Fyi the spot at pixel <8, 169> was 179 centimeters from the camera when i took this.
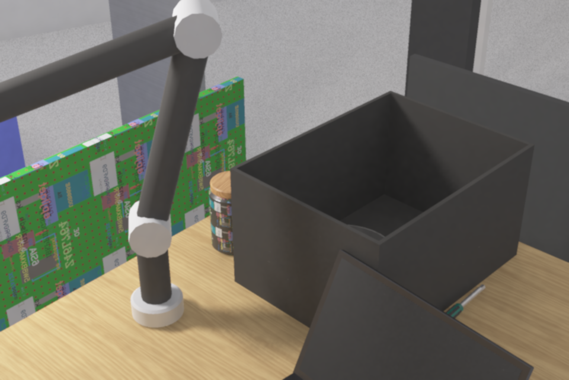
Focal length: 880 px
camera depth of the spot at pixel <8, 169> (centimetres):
179
